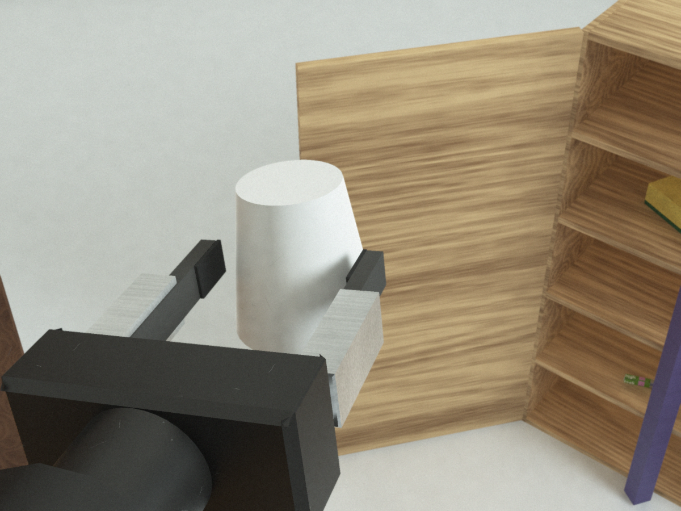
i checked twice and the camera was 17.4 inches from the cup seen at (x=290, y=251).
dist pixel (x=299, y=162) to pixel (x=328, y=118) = 26.3 inches
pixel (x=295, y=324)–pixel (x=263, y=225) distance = 1.9 inches
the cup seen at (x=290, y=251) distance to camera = 17.4 inches
